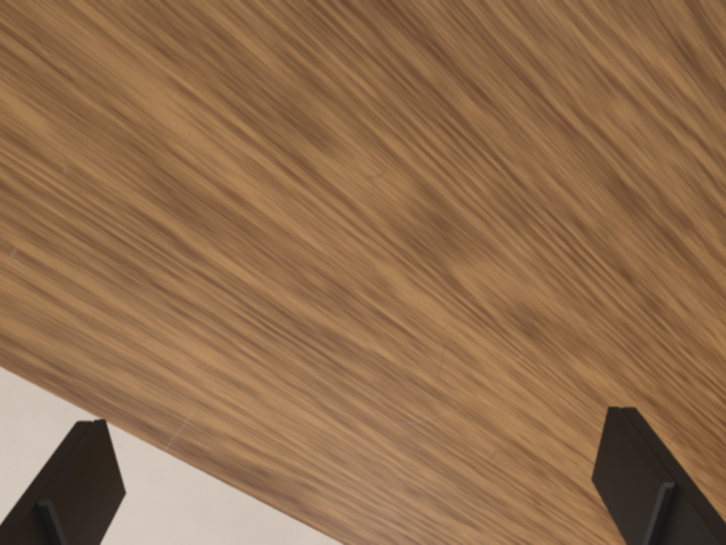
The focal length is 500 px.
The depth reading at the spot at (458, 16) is 4.9in.
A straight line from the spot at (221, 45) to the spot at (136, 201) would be 1.8in long.
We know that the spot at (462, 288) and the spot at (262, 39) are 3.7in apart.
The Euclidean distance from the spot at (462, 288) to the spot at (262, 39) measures 3.7in.
